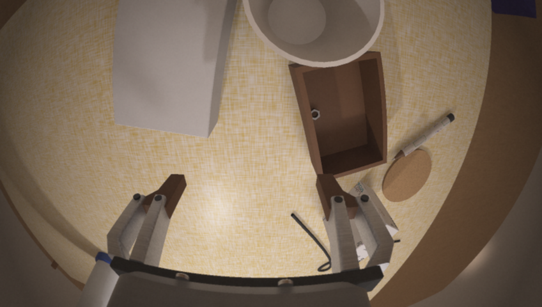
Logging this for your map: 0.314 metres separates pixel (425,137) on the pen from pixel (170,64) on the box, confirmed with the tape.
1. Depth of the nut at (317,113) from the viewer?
0.213 metres
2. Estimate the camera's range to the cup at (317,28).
0.173 metres
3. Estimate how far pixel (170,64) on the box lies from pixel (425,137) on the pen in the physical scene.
0.314 metres
